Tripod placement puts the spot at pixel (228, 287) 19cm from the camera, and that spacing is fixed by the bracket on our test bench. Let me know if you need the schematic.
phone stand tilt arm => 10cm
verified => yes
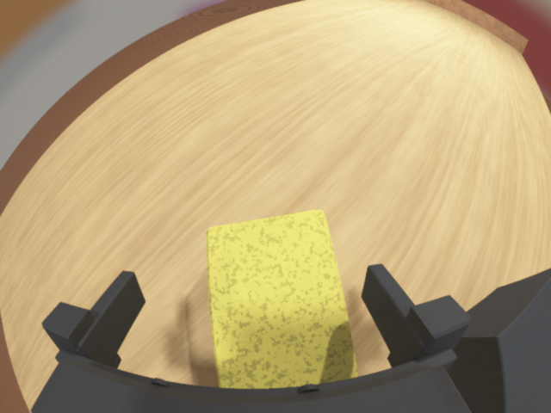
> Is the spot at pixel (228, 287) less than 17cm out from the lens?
No.
